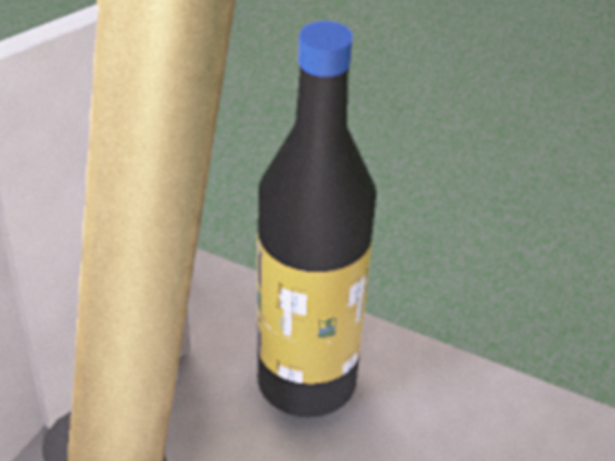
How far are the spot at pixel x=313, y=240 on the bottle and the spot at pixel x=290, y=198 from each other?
3.1 cm.
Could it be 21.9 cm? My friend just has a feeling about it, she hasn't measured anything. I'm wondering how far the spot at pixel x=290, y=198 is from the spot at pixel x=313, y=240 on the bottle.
3.1 cm.
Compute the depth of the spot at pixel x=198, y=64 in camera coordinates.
39.3 cm.
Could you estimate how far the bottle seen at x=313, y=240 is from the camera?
67.3 cm.
